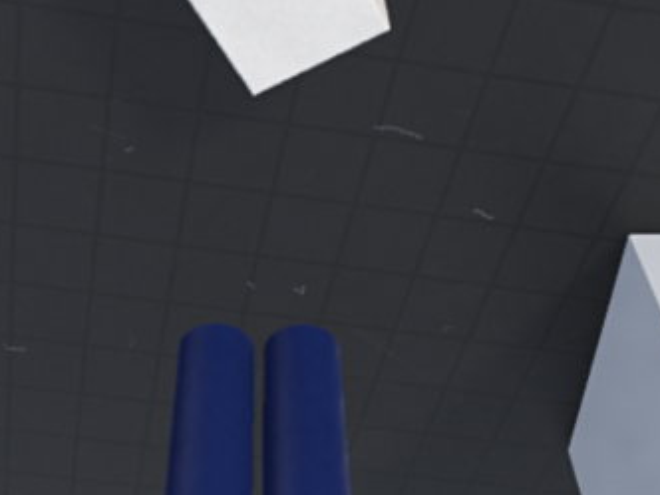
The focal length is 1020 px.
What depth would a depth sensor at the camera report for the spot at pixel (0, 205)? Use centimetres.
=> 26.9cm
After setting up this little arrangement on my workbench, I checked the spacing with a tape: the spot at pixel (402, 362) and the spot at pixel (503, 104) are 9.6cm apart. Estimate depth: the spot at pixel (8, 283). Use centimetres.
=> 28.7cm
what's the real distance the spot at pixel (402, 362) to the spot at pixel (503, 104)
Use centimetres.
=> 9.6cm
